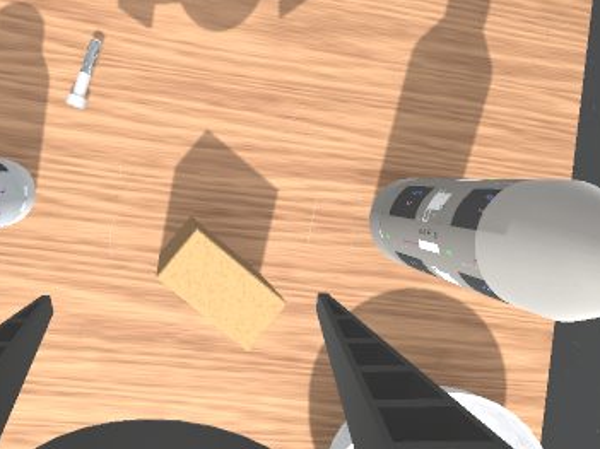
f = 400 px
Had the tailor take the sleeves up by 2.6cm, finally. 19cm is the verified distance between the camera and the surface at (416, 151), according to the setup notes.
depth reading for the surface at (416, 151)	19cm
